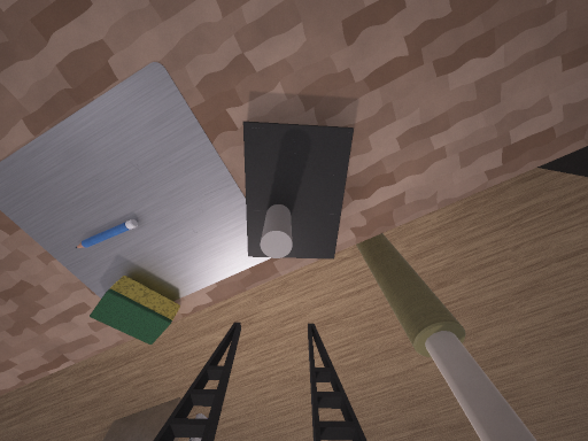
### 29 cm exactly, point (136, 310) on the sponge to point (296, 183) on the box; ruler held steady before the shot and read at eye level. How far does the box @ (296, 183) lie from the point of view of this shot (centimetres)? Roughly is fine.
26 cm

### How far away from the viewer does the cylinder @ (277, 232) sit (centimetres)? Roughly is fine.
21 cm

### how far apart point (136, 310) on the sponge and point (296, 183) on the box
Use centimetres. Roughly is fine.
29 cm

